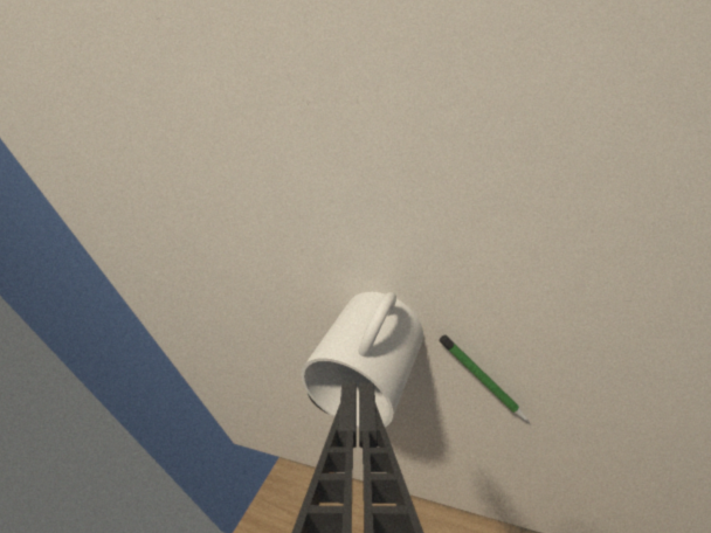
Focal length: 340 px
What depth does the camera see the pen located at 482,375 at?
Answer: approx. 32.7 cm
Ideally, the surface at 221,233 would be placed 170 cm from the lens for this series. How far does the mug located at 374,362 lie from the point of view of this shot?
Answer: approx. 27.4 cm
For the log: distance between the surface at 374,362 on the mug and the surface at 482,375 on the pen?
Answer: approx. 12.1 cm
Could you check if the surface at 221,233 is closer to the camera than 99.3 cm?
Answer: yes
